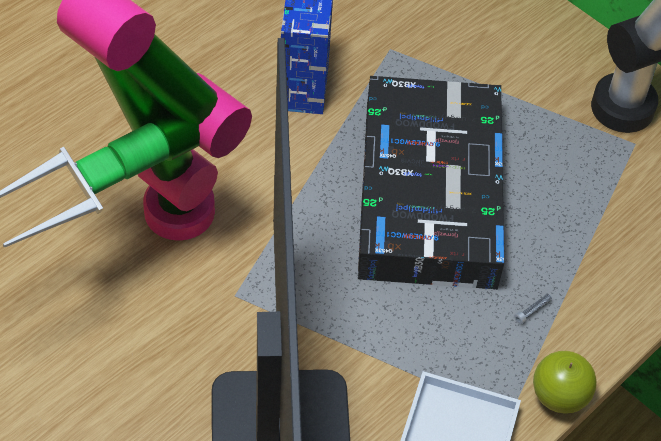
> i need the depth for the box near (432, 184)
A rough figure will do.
Approximately 193 cm.
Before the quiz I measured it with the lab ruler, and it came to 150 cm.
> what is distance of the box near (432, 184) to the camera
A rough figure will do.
150 cm.
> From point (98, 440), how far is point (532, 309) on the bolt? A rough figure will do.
Approximately 45 cm.
